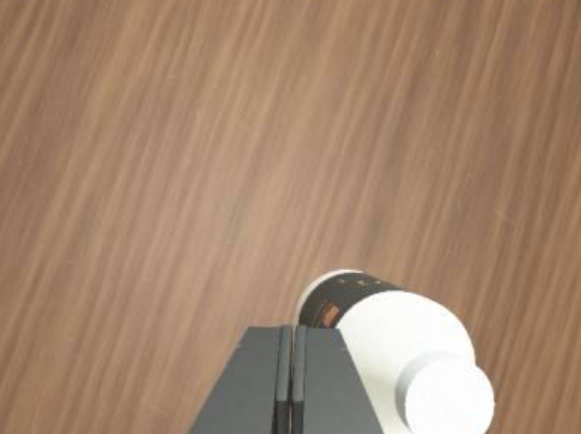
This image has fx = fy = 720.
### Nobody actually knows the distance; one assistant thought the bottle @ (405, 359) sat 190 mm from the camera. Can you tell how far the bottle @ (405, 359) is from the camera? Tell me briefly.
The depth of the bottle @ (405, 359) is 254 mm.

